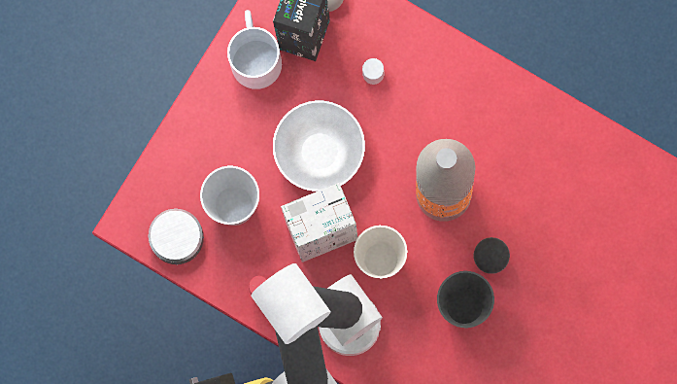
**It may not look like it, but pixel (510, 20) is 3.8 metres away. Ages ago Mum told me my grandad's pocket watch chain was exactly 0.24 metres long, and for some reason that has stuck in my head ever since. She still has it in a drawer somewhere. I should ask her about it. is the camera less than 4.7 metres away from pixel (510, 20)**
Yes.

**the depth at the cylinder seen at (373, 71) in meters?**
Roughly 3.1 metres.

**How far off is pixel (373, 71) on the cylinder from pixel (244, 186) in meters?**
Roughly 0.2 metres.

